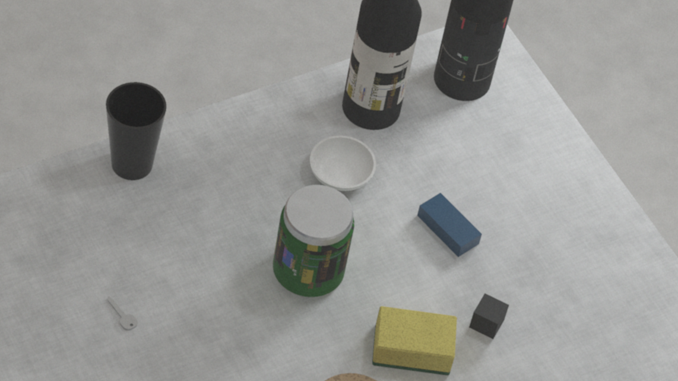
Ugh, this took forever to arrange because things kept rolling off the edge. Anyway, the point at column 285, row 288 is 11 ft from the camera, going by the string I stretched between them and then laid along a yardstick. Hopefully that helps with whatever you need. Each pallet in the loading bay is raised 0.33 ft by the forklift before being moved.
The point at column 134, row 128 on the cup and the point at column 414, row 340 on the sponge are 2 ft apart.
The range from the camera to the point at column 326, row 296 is 11 ft.
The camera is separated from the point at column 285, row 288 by 11 ft.
